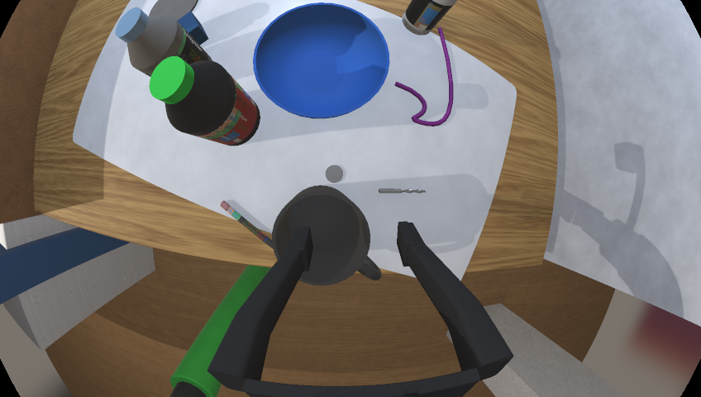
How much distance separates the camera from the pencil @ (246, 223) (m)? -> 0.254
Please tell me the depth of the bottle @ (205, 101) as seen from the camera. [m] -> 0.137
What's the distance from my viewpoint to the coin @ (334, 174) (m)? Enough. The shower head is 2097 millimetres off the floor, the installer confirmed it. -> 0.266
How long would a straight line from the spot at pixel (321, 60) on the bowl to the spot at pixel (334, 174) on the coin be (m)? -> 0.136
